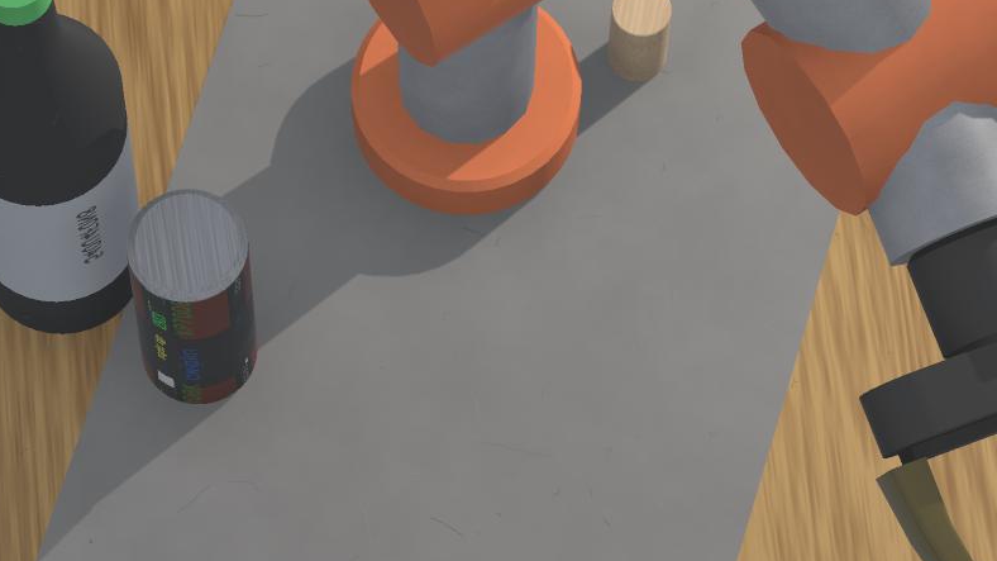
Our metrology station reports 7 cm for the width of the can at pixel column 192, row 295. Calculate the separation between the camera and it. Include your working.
Actual span ≈ 7.0 cm (given)
Endpoints: (134, 305), (250, 288)
Span in the image = √((250 - 134)² + (305 - 288)²) = 117 px
Focal length ≈ 4860 px
Depth = focal length × actual span / span in the image = 4860 × 7.0 / 117 = 290.8 cm
